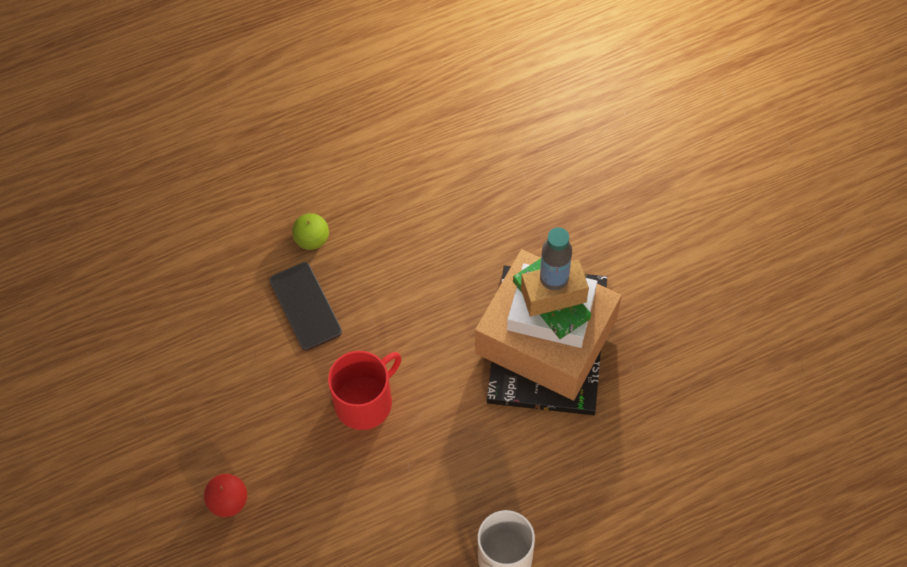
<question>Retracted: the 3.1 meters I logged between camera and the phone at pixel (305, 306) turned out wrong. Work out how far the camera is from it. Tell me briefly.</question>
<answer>Close to 2.31 meters.</answer>
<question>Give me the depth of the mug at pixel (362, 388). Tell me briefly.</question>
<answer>2.24 meters or so.</answer>
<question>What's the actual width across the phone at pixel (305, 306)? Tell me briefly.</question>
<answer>roughly 0.07 meters</answer>
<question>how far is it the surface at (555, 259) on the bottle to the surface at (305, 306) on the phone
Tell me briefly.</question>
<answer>approx 0.5 meters</answer>
